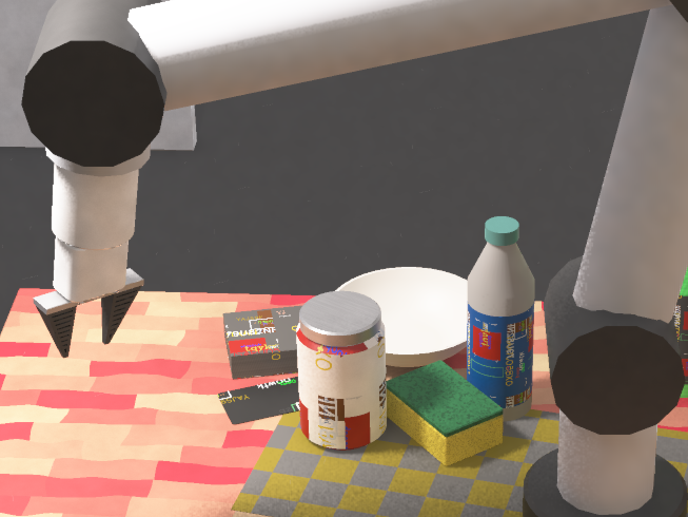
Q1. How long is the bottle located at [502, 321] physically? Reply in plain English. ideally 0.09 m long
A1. around 0.18 m

